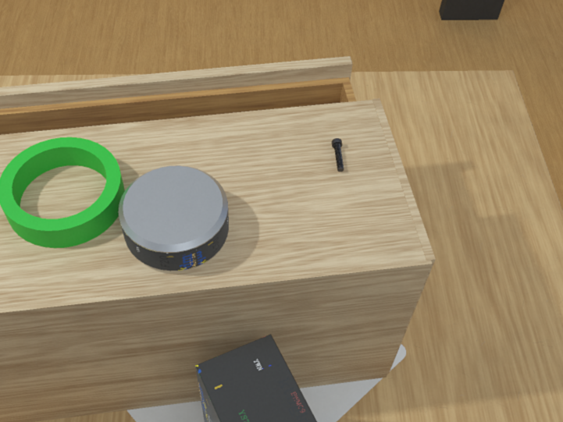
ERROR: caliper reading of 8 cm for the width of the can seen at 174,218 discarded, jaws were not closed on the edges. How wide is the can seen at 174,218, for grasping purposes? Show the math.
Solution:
Depth ~ 51.6 cm
Endpoints: (119, 218), (228, 218)
Size in pixels = 228 - 119 = 109 px
Focal length ~ 680 px
True size = depth * size in pixels / focal length = 51.6 * 109 / 680 = 8.3 cm
